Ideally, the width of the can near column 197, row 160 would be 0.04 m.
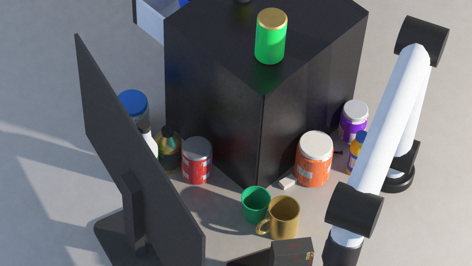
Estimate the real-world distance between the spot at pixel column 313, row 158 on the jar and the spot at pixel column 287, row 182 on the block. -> 0.12 m.
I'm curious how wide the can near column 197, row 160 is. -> 0.07 m.
